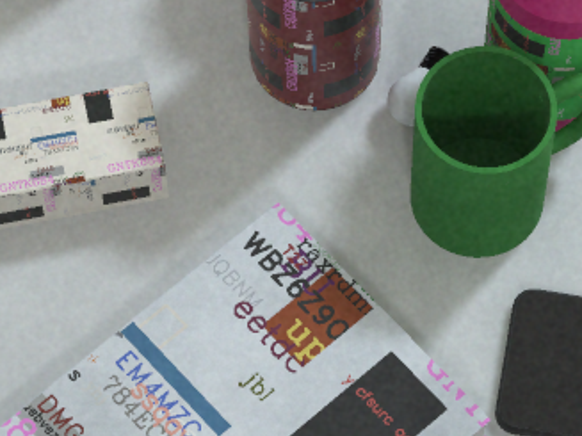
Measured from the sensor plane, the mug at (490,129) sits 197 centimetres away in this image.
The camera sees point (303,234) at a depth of 193 centimetres.
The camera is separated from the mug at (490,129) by 197 centimetres.
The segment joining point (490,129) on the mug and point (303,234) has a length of 15 centimetres.
